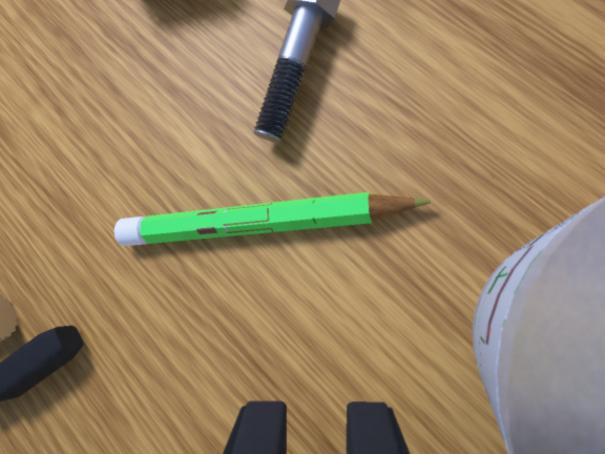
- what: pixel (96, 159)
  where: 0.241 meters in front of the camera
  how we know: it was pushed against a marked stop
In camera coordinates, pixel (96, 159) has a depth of 0.241 meters.
